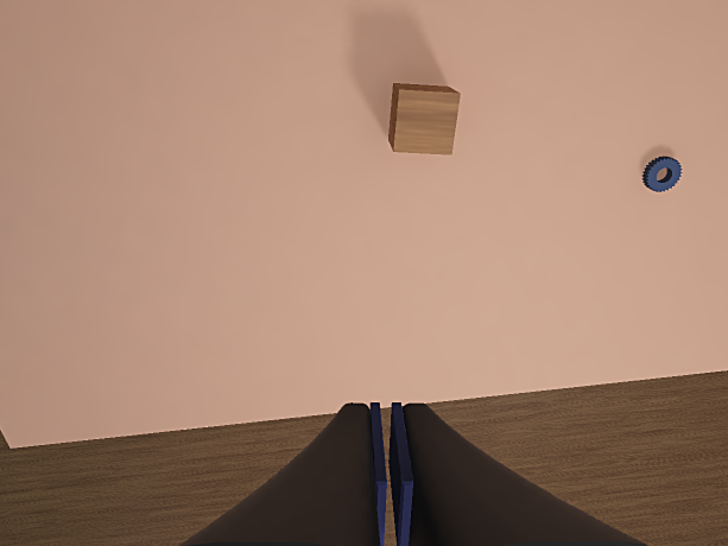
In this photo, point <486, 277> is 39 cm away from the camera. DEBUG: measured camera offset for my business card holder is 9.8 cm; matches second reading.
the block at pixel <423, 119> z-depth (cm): 30.3
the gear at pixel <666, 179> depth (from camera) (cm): 35.9
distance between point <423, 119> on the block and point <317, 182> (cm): 8.7
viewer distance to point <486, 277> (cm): 39
